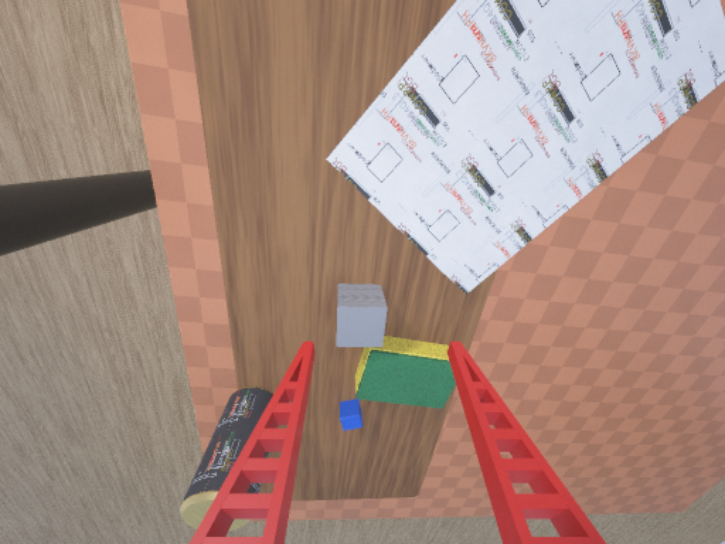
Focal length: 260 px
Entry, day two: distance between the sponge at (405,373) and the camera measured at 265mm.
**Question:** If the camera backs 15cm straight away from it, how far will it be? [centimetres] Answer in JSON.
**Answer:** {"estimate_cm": 41.5}

